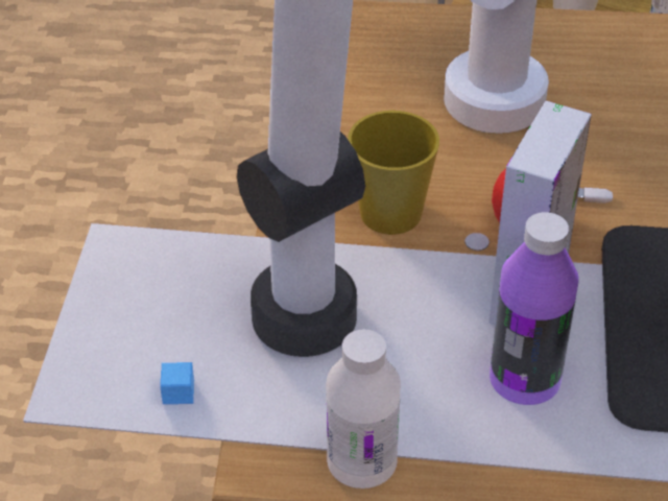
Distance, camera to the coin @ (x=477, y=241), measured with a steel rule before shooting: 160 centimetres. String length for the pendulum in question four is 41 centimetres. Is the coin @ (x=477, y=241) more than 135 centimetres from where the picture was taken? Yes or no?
Yes.
